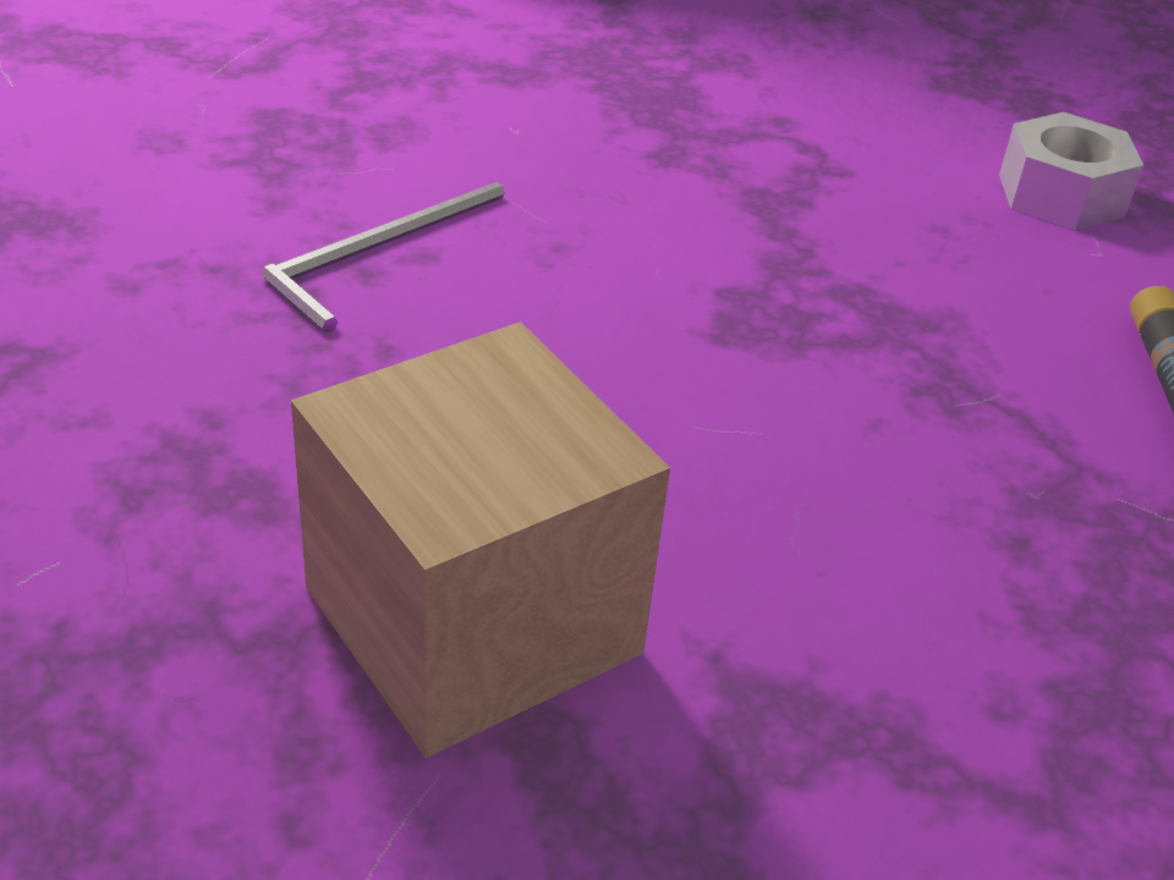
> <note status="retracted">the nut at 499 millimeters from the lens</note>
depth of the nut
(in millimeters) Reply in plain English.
Depth: 398 millimetres.
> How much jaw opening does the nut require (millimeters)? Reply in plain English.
Roughly 35 millimetres.
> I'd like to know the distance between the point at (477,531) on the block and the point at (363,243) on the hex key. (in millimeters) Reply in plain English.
I get 160 millimetres.
